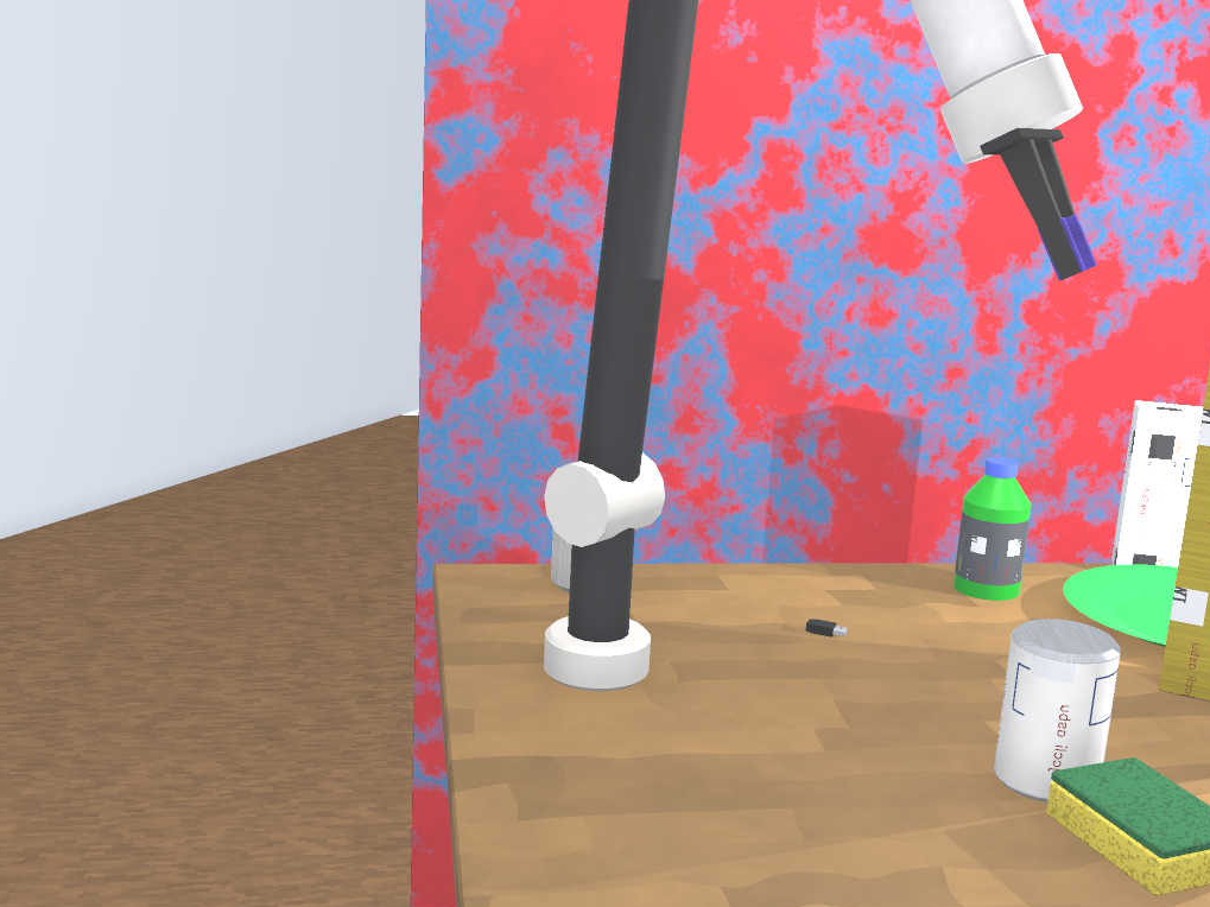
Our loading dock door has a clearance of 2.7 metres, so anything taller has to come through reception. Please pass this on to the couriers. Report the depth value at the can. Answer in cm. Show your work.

Real size ≈ 12.4 cm
Opposite edges: (1043, 800), (1069, 621)
Size in the image = √((1069 − 1043)² + (800 − 621)²) = 181 px
Focal length ≈ 1520 px
Distance from the camera = focal length × real size ÷ size in the image = 1520 × 12.4 ÷ 181 = 104.1 cm
